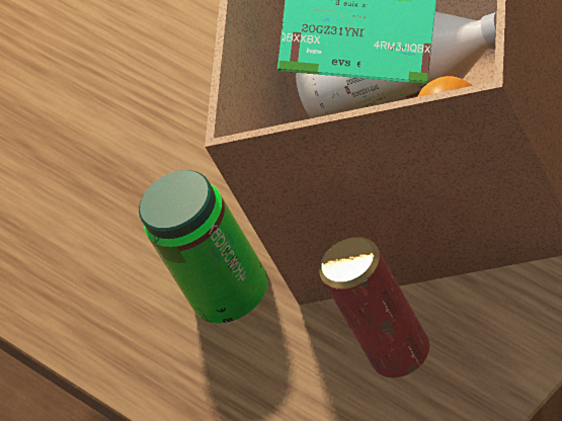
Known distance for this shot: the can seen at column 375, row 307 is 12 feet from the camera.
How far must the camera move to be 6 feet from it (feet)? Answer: 6
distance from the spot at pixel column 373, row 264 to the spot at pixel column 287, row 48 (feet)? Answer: 0.9
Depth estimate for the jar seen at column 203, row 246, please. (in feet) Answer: 12.4
